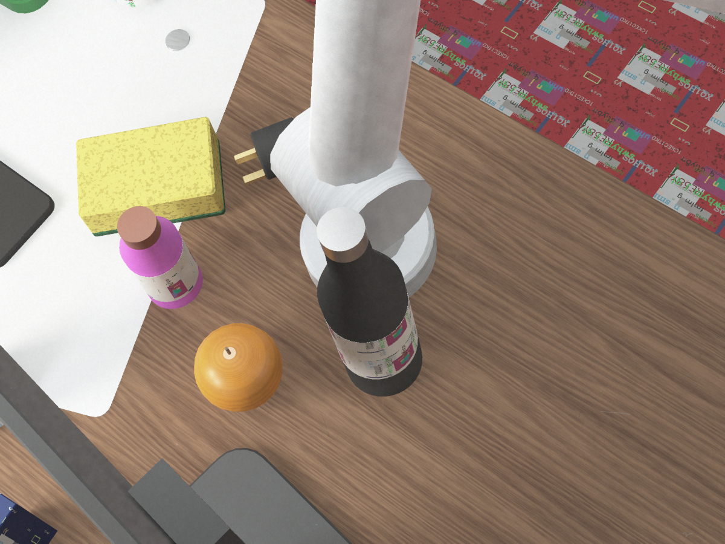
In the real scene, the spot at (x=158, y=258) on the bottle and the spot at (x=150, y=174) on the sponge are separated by 108 mm, point to point.
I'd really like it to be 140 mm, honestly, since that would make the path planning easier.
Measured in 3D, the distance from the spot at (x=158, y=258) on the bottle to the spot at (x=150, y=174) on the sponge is 108 mm.
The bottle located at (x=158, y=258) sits 964 mm from the camera.
